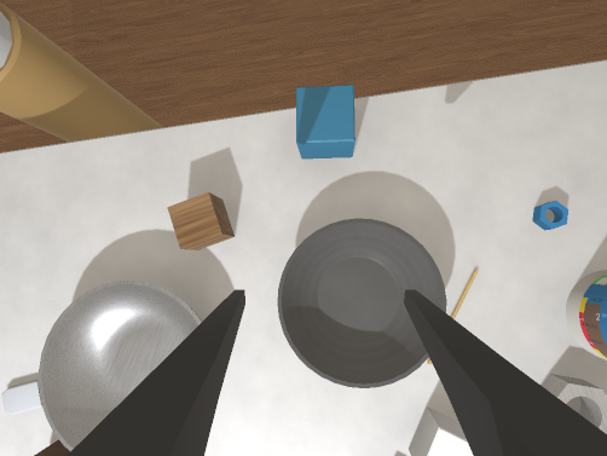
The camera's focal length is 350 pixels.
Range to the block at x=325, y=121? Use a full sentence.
Seen from the camera, the block at x=325, y=121 lies at a depth of 9.8 in.
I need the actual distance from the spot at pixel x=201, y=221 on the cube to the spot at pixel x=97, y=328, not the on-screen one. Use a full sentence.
Between the spot at pixel x=201, y=221 on the cube and the spot at pixel x=97, y=328, the distance is 5 in.
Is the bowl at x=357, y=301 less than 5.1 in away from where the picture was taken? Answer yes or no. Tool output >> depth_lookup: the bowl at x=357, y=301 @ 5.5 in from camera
no
